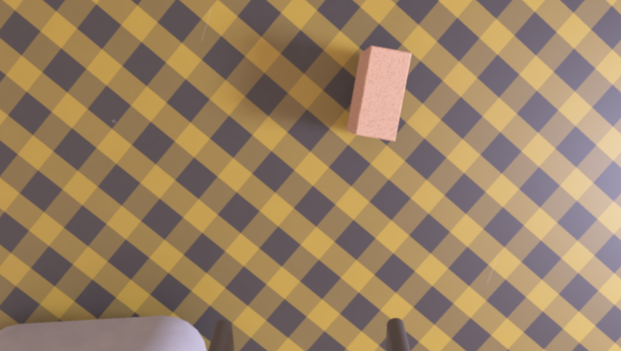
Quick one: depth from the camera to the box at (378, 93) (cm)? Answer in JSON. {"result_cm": 39.2}
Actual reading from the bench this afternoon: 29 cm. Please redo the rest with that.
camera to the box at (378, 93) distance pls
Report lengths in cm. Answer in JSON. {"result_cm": 29}
